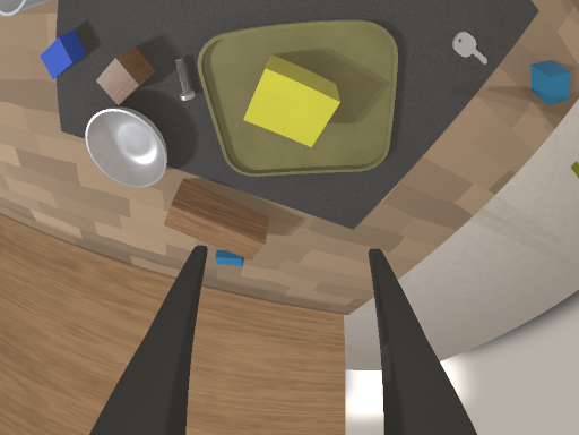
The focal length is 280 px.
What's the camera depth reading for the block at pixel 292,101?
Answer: 21.3 cm
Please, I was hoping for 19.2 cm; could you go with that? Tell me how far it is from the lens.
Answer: 21.3 cm
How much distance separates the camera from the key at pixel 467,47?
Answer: 18.9 cm
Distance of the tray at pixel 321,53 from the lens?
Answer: 21.8 cm
